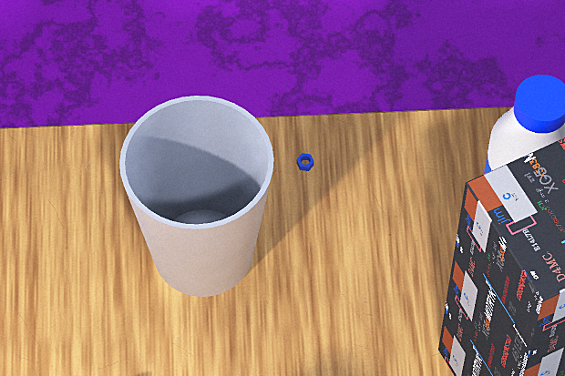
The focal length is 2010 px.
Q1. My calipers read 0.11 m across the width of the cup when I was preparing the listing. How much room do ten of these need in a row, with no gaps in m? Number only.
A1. 1.1

